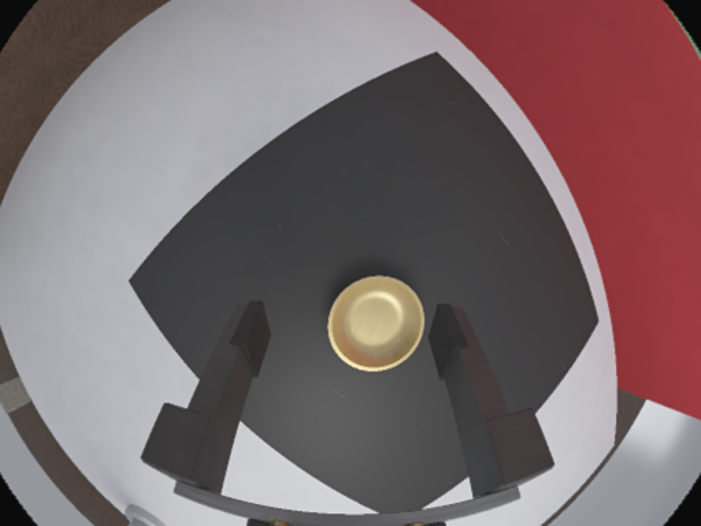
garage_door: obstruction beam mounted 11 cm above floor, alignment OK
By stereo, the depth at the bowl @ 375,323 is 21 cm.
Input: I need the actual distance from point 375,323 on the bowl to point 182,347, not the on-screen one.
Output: I get 18.2 cm.
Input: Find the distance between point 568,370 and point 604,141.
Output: I get 39.6 cm.
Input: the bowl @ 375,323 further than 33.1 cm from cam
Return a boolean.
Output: False
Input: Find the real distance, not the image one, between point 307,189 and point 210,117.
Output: I get 13.1 cm.
